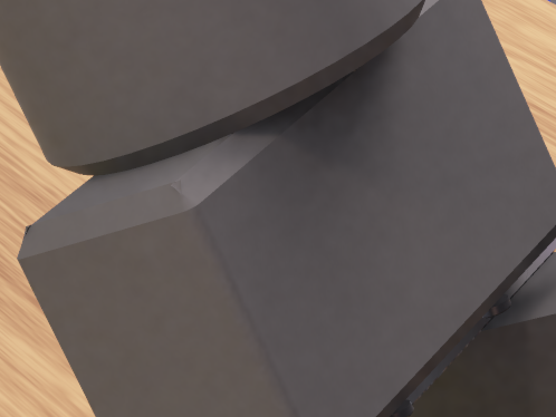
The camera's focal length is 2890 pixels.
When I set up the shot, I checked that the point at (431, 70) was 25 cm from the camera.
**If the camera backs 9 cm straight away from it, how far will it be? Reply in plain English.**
That comes to 34 cm.

